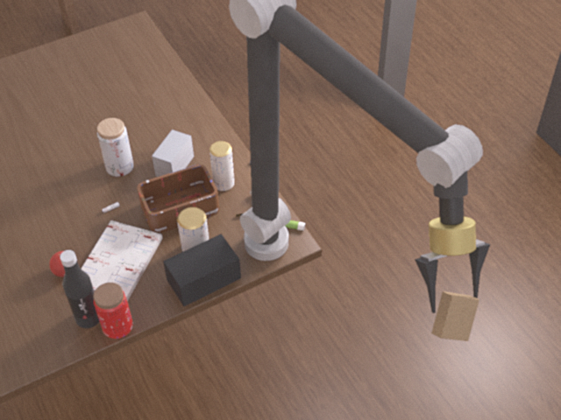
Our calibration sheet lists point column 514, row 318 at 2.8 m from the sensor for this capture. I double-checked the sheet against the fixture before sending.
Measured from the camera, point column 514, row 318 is 2.8 m away.
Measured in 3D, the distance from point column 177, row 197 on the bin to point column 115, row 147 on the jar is 0.2 m.
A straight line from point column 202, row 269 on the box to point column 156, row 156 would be 0.4 m long.
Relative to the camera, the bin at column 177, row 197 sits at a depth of 2.2 m.
